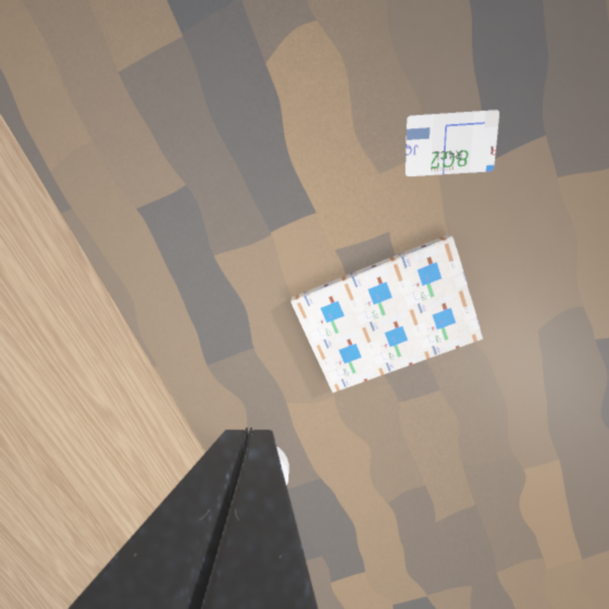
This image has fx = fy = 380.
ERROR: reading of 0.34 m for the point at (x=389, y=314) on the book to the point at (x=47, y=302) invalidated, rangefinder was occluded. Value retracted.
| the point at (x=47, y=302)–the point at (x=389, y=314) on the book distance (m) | 1.19 |
